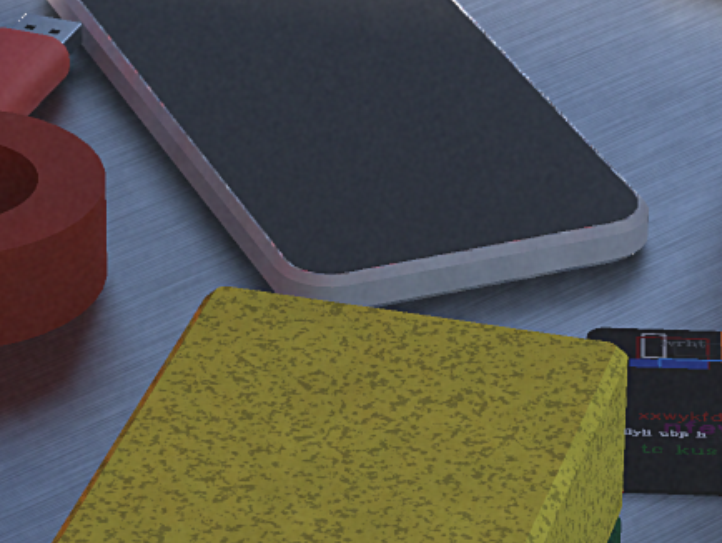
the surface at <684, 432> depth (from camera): 85.2 cm
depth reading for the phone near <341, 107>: 94 cm
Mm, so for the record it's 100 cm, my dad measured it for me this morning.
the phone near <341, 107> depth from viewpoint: 100 cm
